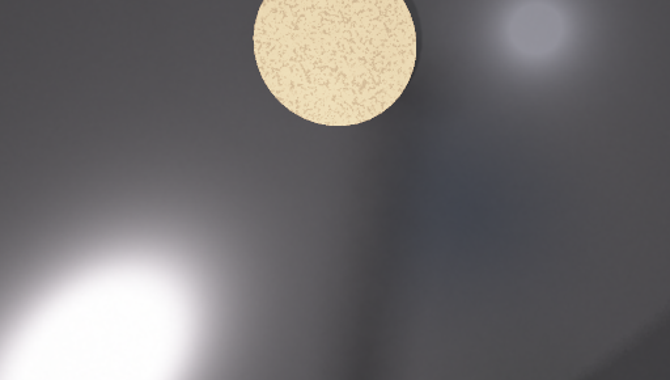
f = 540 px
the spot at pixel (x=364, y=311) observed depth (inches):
15.3
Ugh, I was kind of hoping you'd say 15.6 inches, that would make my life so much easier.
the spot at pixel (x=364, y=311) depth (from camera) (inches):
15.3
